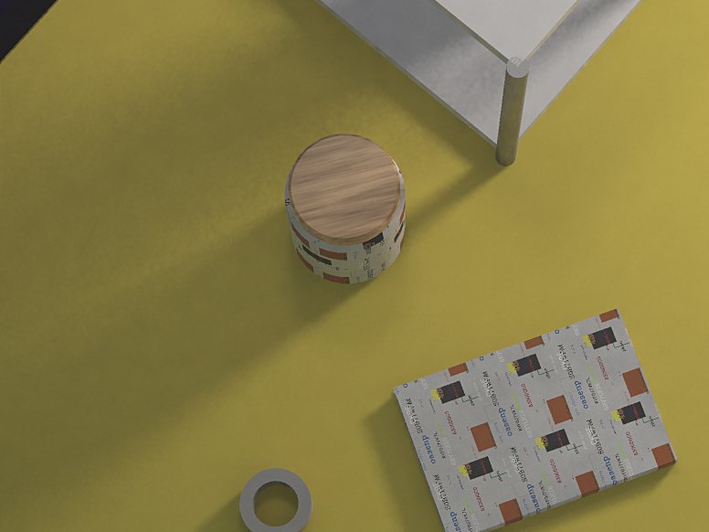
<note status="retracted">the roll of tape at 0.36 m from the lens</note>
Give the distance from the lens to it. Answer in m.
1.68 m
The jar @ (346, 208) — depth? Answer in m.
1.63 m
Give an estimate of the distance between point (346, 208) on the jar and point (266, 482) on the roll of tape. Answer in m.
0.21 m
